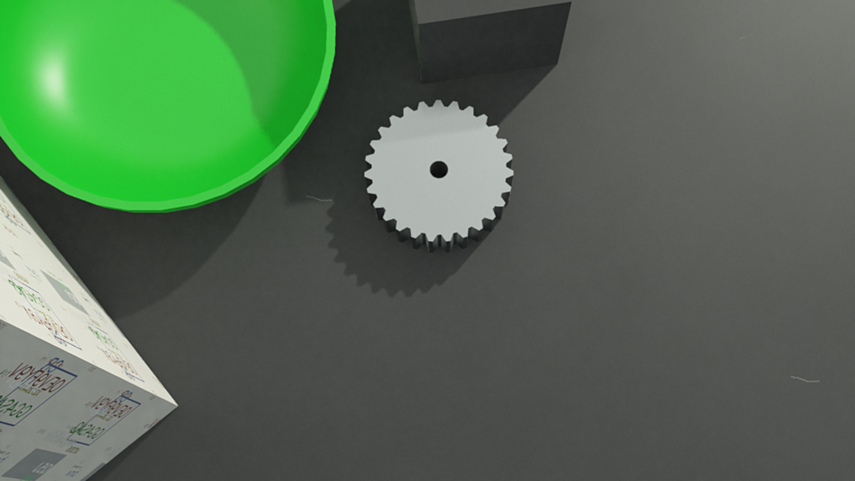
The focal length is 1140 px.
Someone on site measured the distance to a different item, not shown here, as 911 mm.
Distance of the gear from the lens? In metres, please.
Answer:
Depth: 0.412 m.
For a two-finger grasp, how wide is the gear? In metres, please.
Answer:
About 0.053 m.
